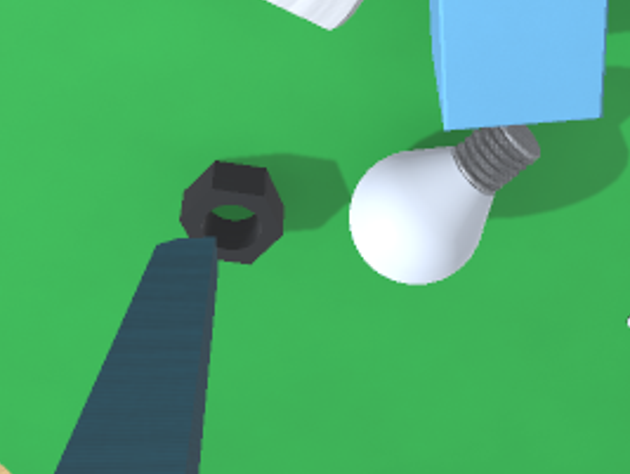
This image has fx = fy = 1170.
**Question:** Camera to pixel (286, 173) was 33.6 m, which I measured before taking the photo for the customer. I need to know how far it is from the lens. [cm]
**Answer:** About 33.6 cm, going by the photo. Is 33.6 m a typo?

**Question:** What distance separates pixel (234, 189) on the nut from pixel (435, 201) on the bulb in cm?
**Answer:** about 5.7 cm

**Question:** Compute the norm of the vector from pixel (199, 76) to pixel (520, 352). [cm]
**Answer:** about 14.5 cm

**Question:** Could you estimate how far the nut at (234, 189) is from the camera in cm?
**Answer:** about 32.4 cm

